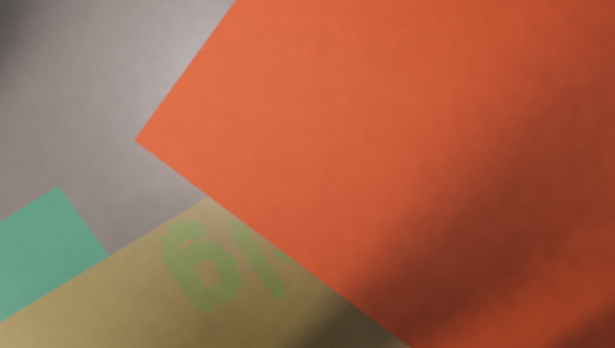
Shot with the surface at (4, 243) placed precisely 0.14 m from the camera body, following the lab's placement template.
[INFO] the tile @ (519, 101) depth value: 0.13 m
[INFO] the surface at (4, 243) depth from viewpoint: 0.14 m
